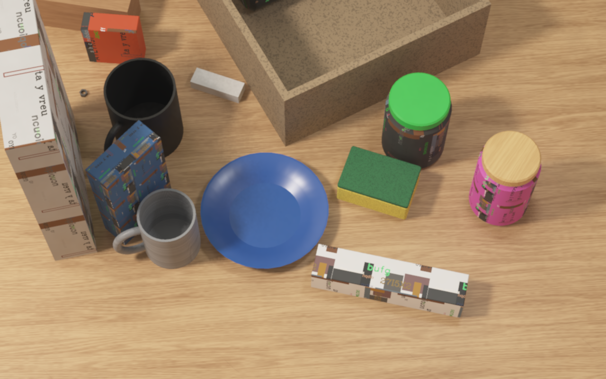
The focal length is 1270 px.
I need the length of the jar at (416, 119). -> 0.12 meters
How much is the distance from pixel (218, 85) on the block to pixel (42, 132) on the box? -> 0.4 meters
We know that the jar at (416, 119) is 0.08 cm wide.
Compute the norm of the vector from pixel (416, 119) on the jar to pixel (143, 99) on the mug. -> 0.38 meters
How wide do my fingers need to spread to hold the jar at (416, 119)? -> 0.08 cm can't be right. It looks like about 0.08 meters.
